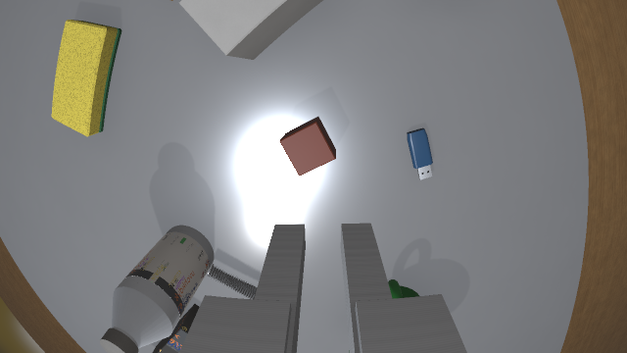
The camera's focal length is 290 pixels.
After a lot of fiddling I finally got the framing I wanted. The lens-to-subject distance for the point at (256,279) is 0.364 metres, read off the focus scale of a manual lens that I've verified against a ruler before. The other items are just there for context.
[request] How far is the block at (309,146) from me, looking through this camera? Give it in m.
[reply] Roughly 0.256 metres
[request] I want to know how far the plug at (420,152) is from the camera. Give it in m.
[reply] Roughly 0.28 metres
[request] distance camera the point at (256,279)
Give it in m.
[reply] 0.364 metres
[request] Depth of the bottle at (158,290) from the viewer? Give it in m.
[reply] Roughly 0.237 metres
